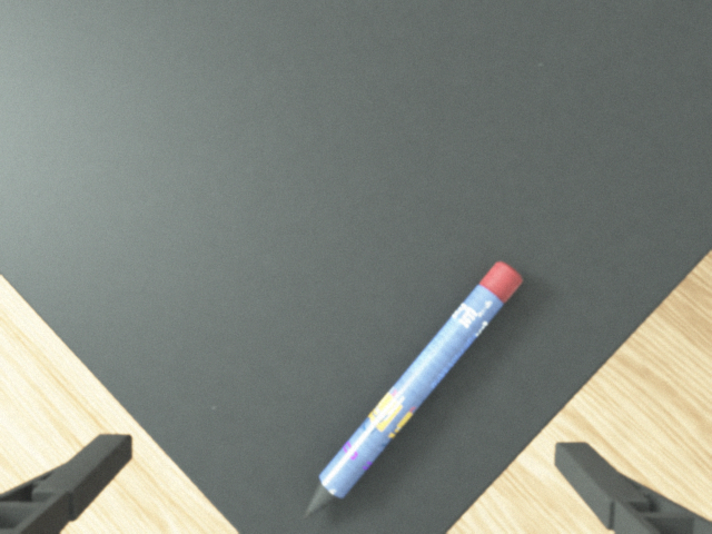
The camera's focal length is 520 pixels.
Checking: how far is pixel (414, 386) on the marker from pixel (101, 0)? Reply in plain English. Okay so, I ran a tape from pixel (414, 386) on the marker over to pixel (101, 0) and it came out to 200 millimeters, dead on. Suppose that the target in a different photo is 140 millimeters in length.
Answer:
I get 200 millimeters.
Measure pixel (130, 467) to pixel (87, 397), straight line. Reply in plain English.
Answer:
It comes to 155 millimeters.
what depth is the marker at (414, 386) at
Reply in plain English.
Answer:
179 millimeters from the camera.
